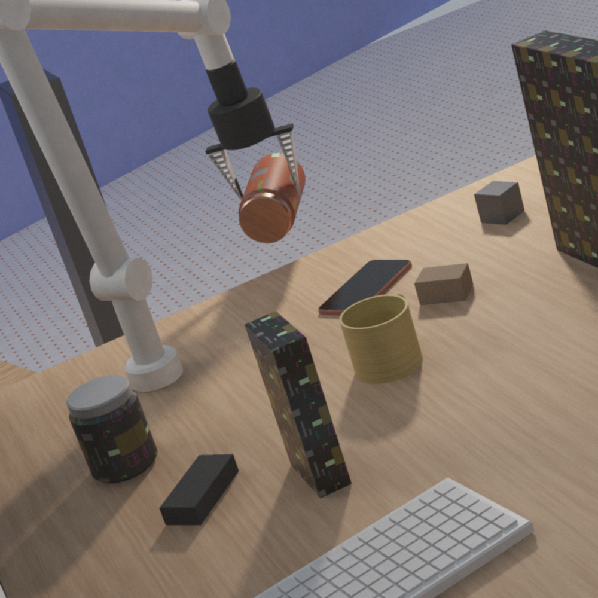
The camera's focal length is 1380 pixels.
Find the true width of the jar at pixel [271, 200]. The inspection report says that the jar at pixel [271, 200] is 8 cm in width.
8 cm
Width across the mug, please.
Approx. 8 cm
